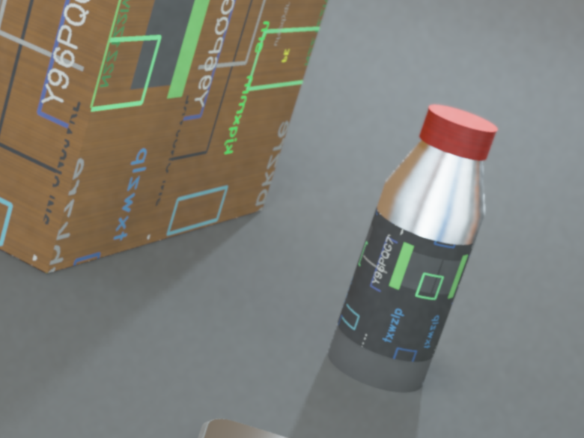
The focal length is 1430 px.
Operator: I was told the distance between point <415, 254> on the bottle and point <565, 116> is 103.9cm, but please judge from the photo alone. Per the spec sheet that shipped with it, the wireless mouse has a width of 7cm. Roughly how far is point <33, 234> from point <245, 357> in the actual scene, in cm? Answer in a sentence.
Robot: A string stretched from point <33, 234> to point <245, 357> would measure 10.7cm.
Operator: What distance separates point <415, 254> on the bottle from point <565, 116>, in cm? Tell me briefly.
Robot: Straight-line distance, point <415, 254> on the bottle to point <565, 116>: 80.8cm.
